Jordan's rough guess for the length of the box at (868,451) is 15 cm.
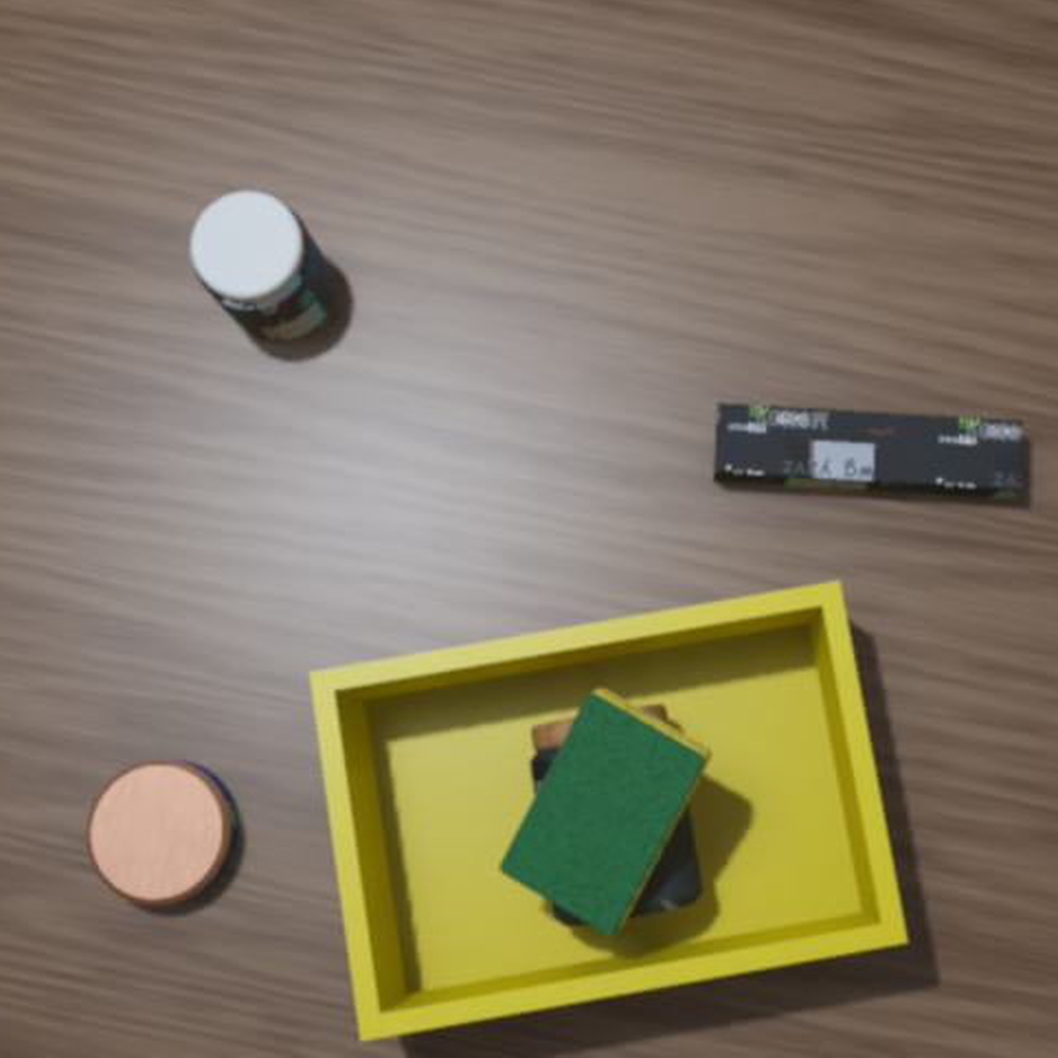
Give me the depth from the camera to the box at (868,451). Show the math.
True size ≈ 18.5 cm
Opposite edges: (717, 442), (1021, 460)
Apparent size = √((1021 - 717)² + (460 - 442)²) = 305 px
Focal length ≈ 2060 px
Depth = focal length × true size / apparent size = 2060 × 18.5 / 305 = 125.0 cm
